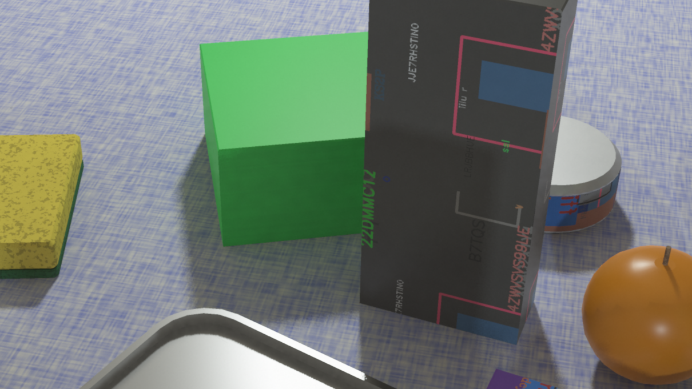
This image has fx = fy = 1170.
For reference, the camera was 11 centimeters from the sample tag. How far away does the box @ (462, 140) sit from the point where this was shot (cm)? About 54.9 centimeters
